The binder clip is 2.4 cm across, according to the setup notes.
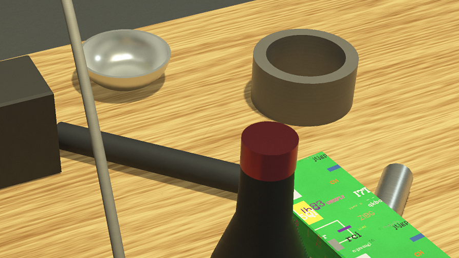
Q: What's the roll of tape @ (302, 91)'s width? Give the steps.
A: Distance from the camera ≈ 89.5 cm
Opposite edges: (252, 74), (355, 80)
Apparent size = √((355 - 252)² + (80 - 74)²) = 103 px
Focal length ≈ 950 px
Real size = distance from the camera × apparent size / focal length = 89.5 × 103 / 950 = 9.7 cm
